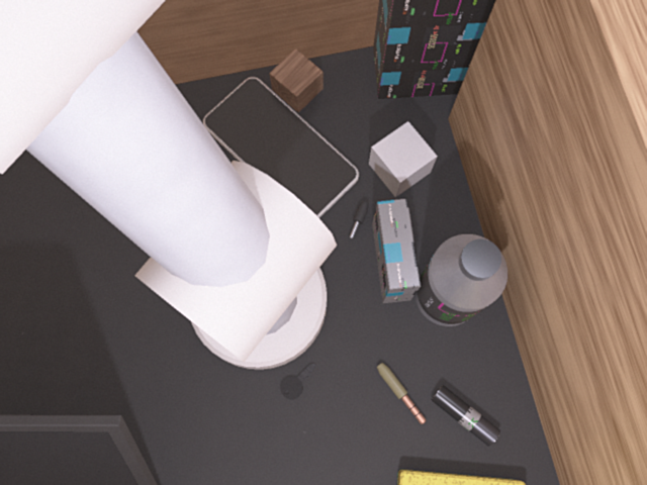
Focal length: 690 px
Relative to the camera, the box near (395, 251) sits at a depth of 603 millimeters.
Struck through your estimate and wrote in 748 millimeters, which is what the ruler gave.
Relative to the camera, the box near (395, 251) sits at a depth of 748 millimeters.
